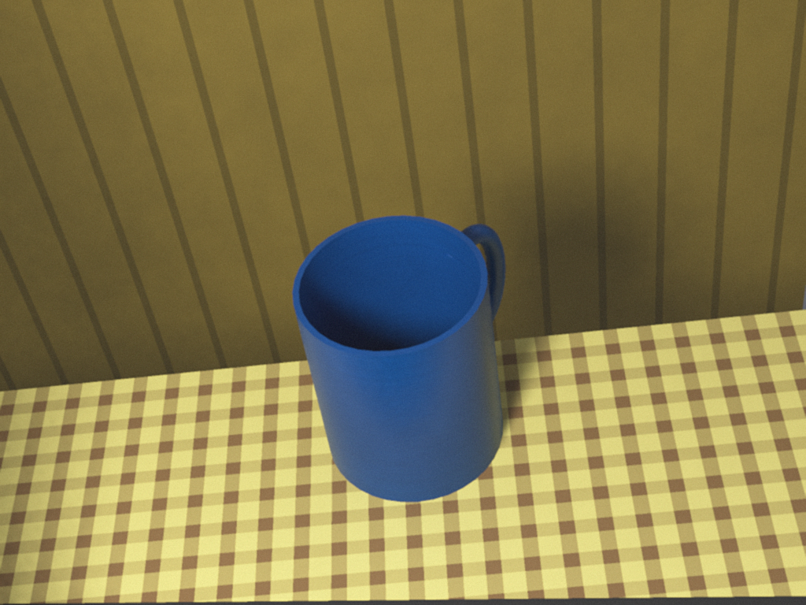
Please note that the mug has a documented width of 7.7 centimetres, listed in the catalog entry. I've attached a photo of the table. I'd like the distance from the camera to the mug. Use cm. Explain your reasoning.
Actual size ≈ 7.7 cm (from the question)
Edges: (307, 357), (495, 360)
Apparent size = √((495 − 307)² + (360 − 357)²) = 188 px
Focal length ≈ 1400 px
Depth = focal length × actual size / apparent size = 1400 × 7.7 / 188 = 57.3 cm
